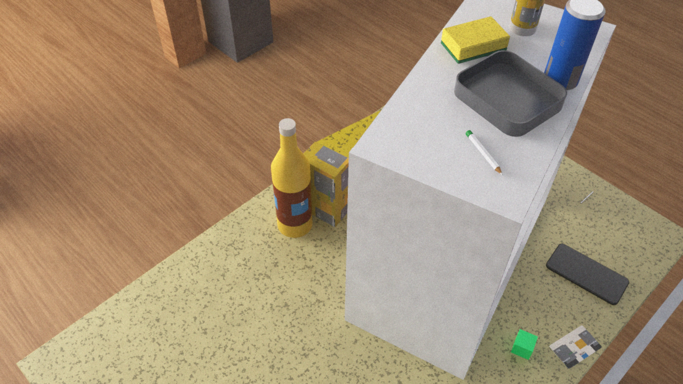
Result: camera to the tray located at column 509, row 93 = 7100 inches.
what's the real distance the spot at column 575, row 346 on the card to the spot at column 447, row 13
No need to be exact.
~83 inches
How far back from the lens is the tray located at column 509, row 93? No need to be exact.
About 38 inches, going by the photo. Is 7100 inches a typo?
